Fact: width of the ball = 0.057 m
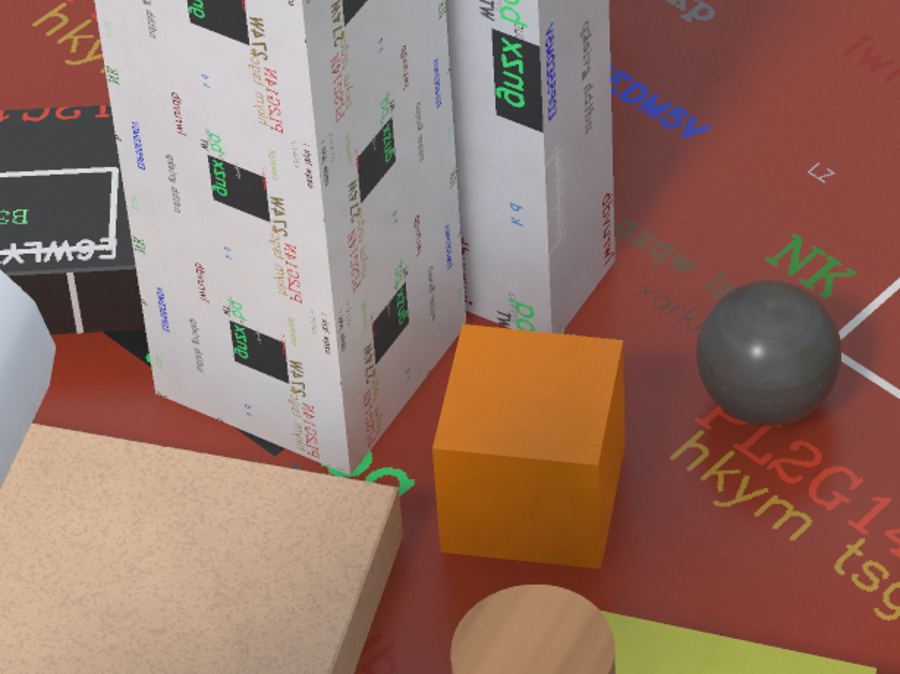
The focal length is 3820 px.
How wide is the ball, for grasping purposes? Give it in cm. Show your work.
Physical size ≈ 5.7 cm (from the question)
So the width is 5.7 cm.
